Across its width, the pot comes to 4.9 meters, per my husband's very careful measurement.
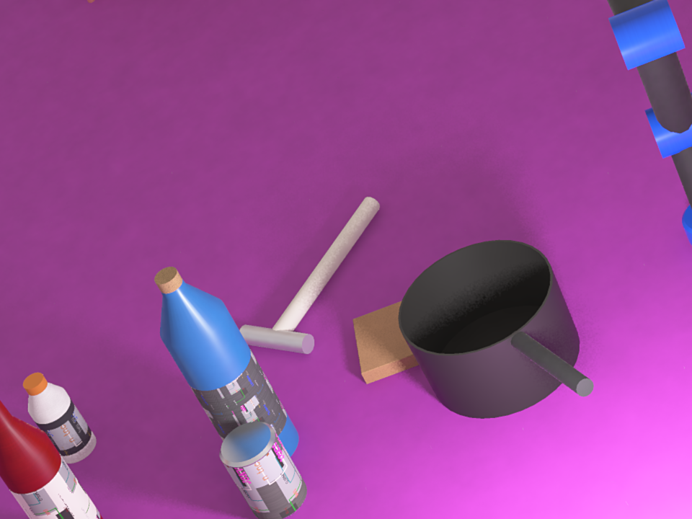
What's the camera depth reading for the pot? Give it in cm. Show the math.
4.9 meters can't be right, so I'll go by the picture.
Physical span ≈ 19.2 cm
Edge pixels: (419, 364), (566, 305)
Apparent span = √((566 − 419)² + (364 − 305)²) = 158 px
Focal length ≈ 2190 px
Depth = focal length × physical span ÷ apparent span = 2190 × 19.2 ÷ 158 = 266.1 cm
